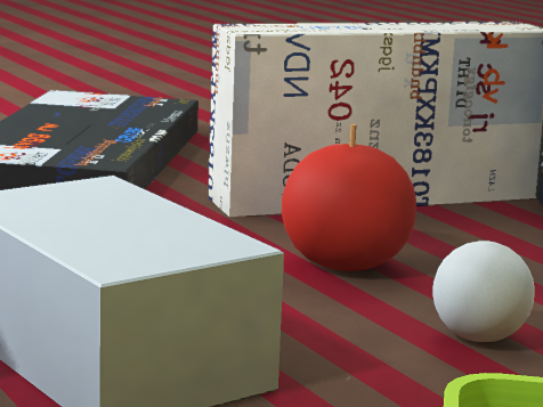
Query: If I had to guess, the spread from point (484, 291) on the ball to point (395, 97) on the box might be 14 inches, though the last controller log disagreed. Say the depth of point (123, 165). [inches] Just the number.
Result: 26.9
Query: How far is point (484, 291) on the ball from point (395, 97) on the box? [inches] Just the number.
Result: 8.3
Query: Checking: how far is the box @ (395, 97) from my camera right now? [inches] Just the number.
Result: 27.1
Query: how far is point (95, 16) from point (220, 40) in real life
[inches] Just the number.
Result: 28.9
